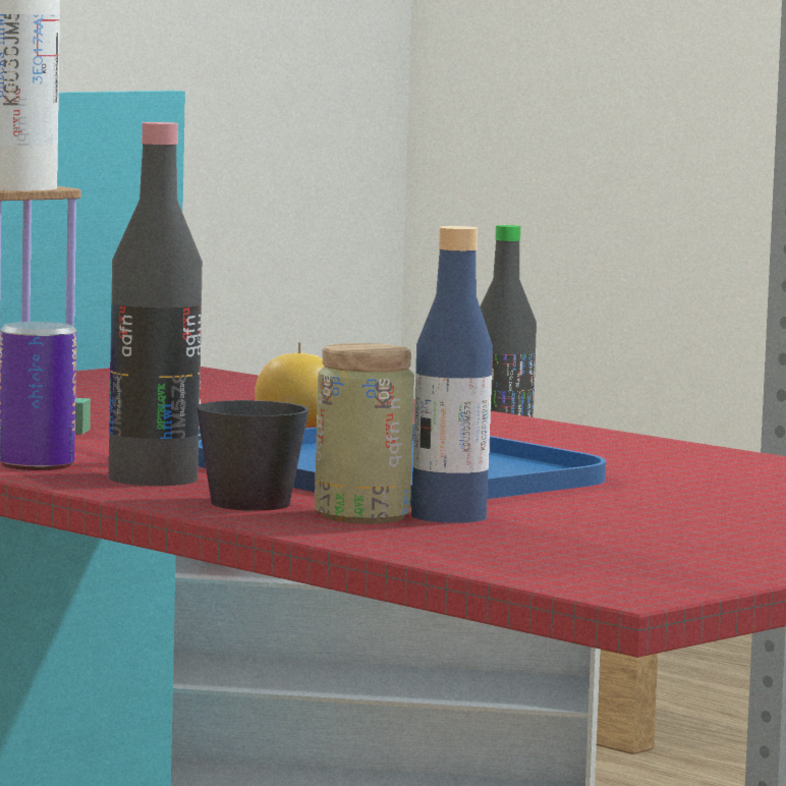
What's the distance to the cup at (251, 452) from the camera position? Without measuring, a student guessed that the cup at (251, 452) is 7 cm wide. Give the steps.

Real span ≈ 7.6 cm
Endpoints: (204, 455), (298, 455)
Apparent span = 298 - 204 = 94 px
Focal length ≈ 3090 px
Depth = focal length × real span / apparent span = 3090 × 7.6 / 94 = 249.8 cm
